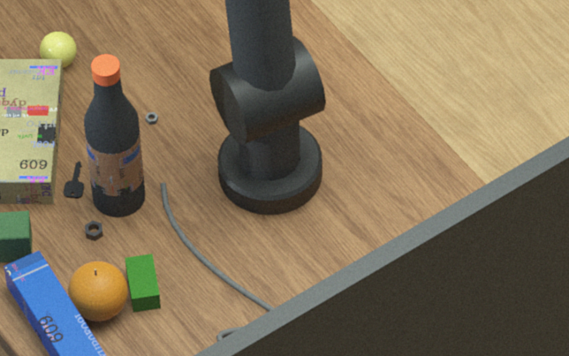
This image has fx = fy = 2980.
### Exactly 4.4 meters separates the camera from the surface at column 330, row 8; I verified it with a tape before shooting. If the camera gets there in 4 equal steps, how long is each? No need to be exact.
1.1 meters

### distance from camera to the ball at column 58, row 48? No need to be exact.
3.5 meters

